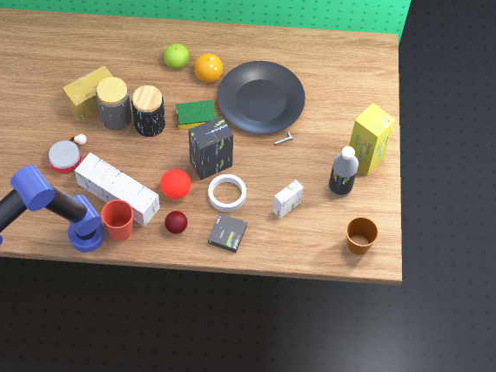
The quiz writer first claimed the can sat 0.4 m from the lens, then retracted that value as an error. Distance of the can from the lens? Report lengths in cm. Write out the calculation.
True size ~ 8.5 cm
Opposite edges: (48, 156), (81, 156)
Size in the image = 81 - 48 = 33 px
Focal length ~ 970 px
Distance from the camera = focal length * true size / size in the image = 970 * 8.5 / 33 = 249.8 cm
